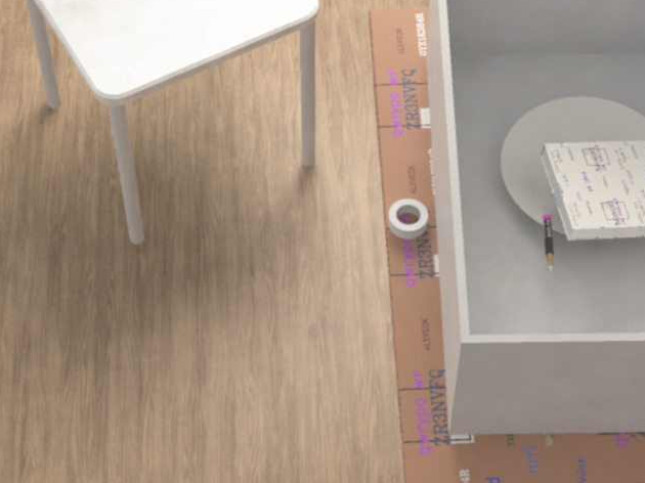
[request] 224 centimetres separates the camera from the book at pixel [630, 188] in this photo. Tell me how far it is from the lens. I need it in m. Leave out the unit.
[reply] 2.24
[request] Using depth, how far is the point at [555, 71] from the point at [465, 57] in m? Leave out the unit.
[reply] 0.13
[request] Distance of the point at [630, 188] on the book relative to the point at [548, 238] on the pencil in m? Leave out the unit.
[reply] 0.13
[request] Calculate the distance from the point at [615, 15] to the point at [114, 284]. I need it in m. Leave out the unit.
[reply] 1.31
